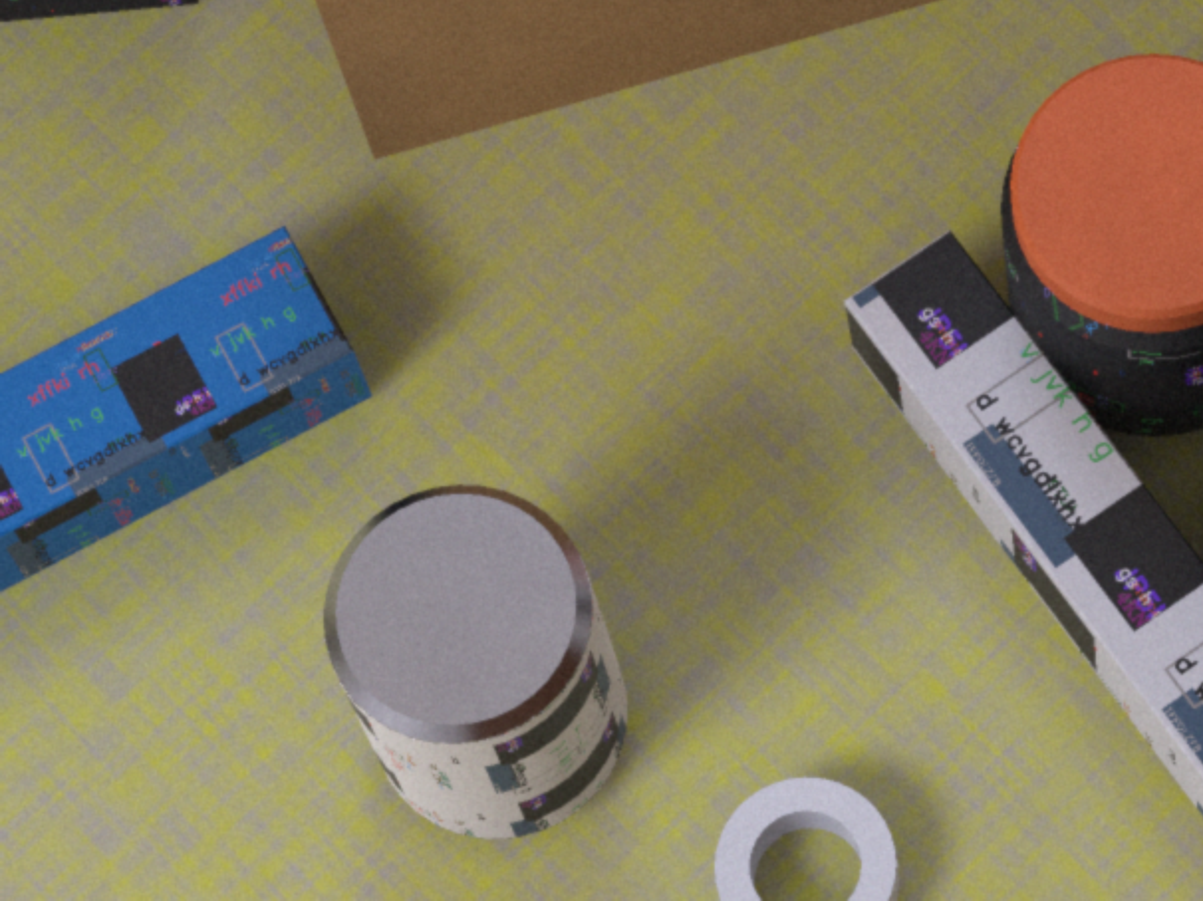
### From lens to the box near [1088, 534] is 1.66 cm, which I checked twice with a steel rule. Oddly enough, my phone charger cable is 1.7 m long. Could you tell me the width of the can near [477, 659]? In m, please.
~0.07 m

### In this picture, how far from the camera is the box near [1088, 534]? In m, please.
It looks closer to 1.66 m, so I'd double-check that 1.66 cm.

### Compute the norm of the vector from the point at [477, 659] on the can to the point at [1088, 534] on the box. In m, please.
~0.19 m

